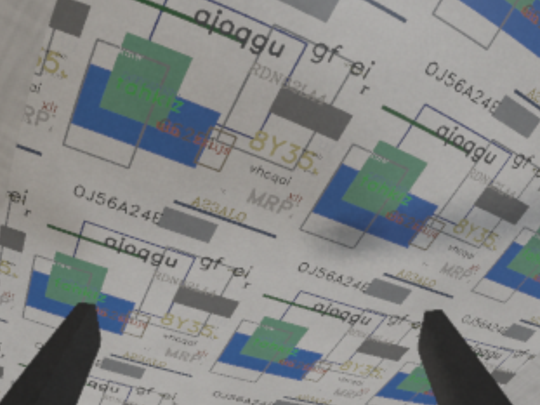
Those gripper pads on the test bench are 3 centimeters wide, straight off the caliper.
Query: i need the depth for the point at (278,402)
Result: 18.9 centimeters
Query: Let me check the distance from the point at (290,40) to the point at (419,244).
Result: 7.4 centimeters
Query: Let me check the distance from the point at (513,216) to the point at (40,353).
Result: 13.8 centimeters
